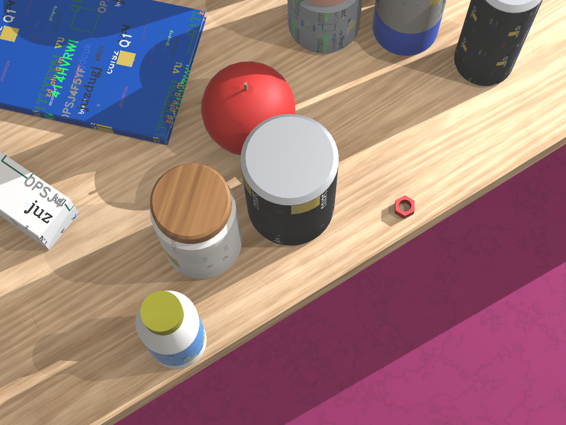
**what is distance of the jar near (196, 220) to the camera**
725 millimetres

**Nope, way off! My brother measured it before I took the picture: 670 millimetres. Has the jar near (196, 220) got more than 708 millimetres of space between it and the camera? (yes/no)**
No

